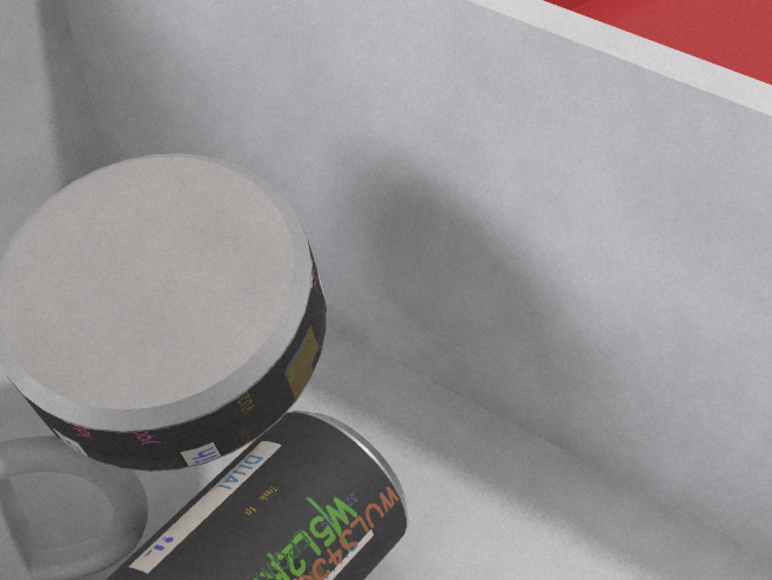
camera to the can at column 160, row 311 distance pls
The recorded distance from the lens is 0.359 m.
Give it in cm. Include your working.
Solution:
Distance = 35.9 cm (from the question)
There's nothing to calculate: the depth is 35.9 cm.
